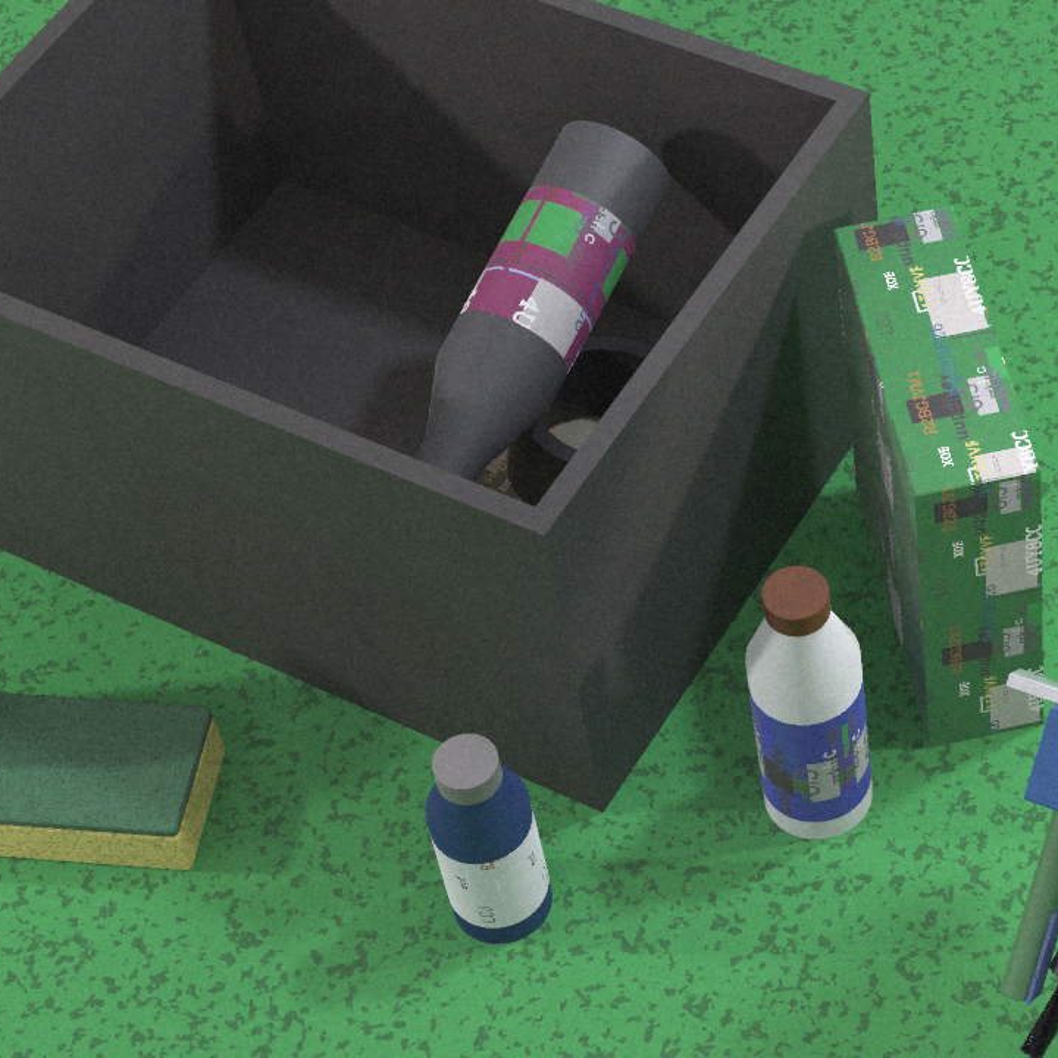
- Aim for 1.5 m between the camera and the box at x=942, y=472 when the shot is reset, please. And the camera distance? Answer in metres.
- 1.4 m
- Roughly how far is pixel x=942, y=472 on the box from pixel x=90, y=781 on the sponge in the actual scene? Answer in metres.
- 0.4 m
